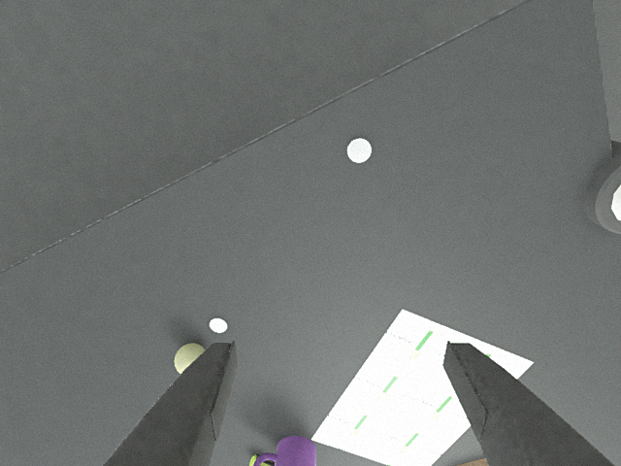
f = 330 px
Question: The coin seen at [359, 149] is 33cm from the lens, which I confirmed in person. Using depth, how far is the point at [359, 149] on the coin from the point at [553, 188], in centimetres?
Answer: 20.4

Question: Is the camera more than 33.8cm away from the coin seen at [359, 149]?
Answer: no

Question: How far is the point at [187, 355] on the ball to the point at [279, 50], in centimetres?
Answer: 84.4

